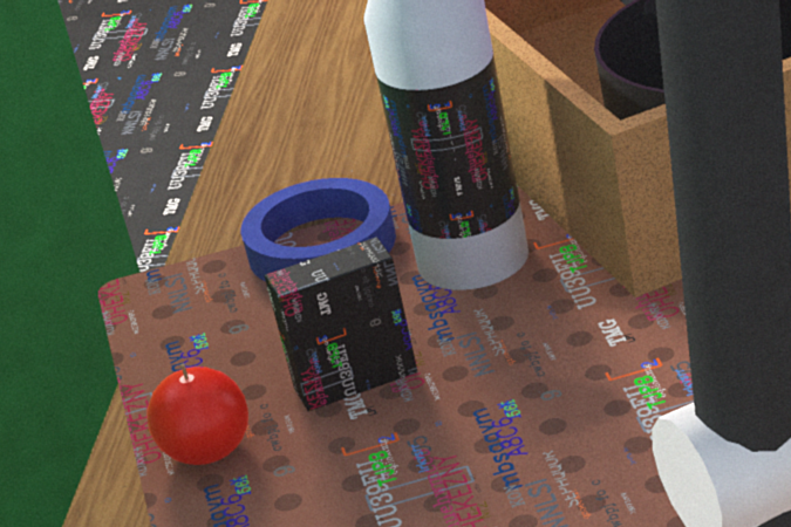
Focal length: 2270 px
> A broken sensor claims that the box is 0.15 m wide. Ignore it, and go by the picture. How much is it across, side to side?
0.08 m
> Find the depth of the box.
1.4 m
